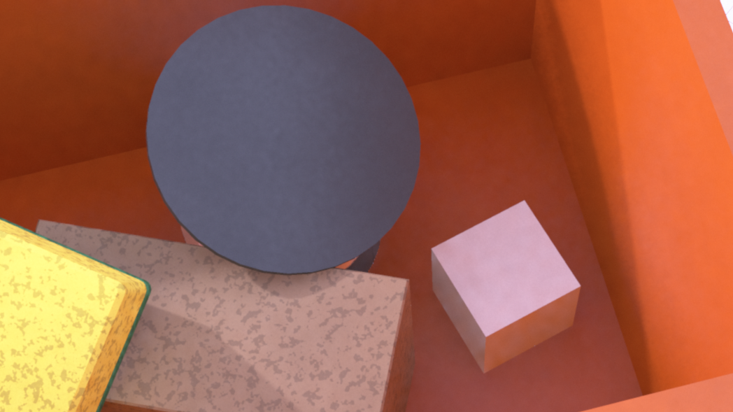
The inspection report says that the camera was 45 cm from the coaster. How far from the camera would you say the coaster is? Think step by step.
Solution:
Depth = 45.0 cm (given)
No estimate is needed, so the answer is 45.0 cm.
